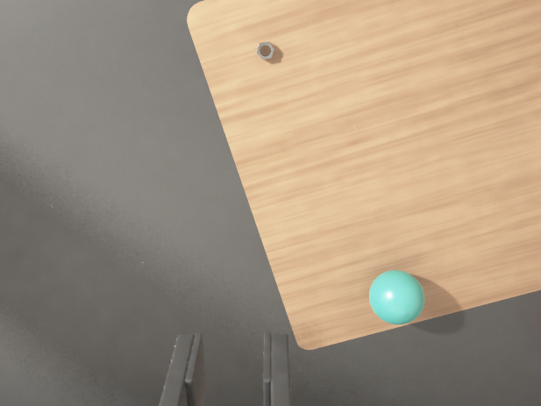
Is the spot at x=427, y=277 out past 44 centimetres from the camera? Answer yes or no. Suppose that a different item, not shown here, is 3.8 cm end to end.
No.
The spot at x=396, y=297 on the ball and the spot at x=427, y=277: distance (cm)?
5.1 centimetres.
